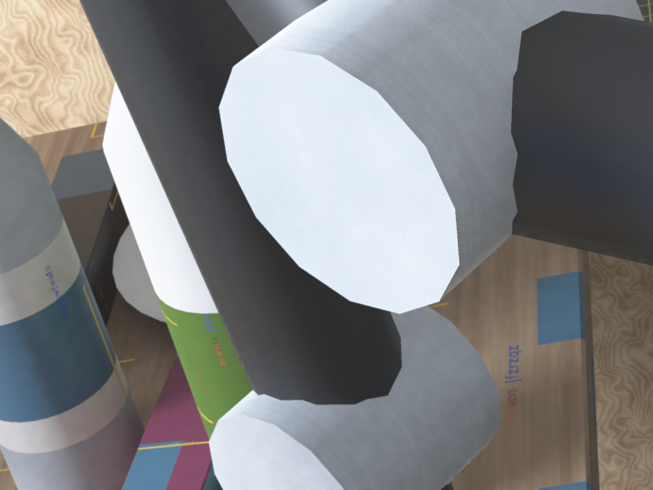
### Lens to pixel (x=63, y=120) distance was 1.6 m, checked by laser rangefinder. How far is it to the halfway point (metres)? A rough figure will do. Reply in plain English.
That would be 0.8 m.

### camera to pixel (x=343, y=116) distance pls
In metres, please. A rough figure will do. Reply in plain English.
That's 0.52 m.

